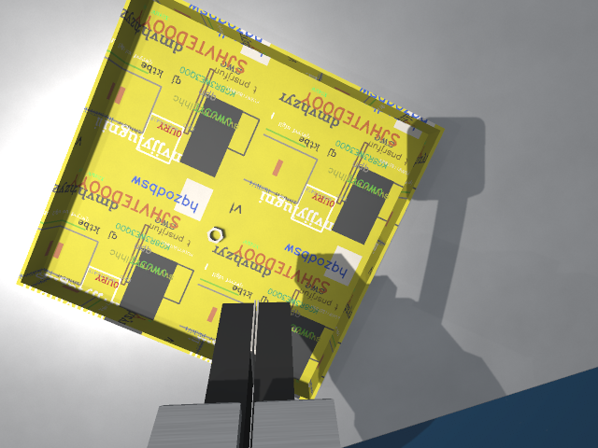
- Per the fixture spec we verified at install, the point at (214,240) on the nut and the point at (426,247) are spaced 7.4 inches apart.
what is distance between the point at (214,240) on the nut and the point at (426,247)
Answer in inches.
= 7.4
